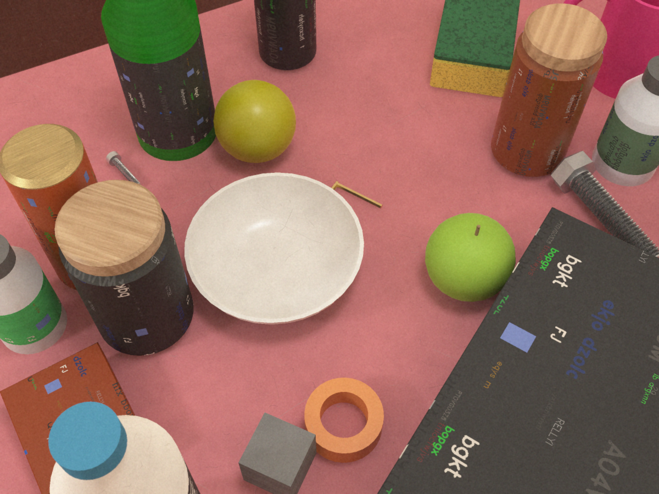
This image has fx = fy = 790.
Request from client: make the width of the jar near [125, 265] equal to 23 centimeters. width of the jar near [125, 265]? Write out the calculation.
Depth ≈ 49.9 cm
Endpoints: (78, 293), (175, 241)
Span in the image = √((175 − 78)² + (293 − 241)²) = 110 px
Physical span = depth × span in the image ÷ focal length = 49.9 × 110 ÷ 790 = 6.9 cm
